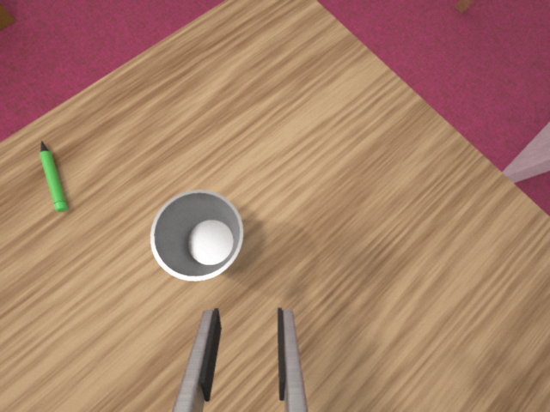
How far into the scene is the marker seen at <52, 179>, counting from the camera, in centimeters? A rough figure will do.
about 32 cm
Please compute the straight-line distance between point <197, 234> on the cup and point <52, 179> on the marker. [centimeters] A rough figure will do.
about 18 cm
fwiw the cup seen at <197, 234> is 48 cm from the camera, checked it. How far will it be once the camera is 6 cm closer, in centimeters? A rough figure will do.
42 cm
